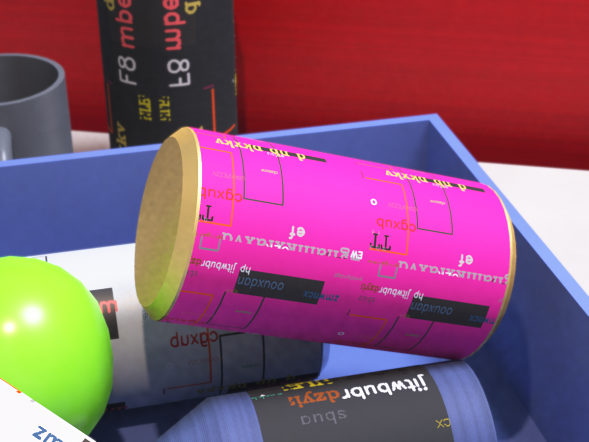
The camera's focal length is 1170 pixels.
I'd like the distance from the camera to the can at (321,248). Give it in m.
0.38 m
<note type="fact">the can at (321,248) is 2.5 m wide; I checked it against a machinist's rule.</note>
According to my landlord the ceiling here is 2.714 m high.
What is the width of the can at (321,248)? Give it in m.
That 2.5 m doesn't fit this picture. I'd estimate 0.064 m.
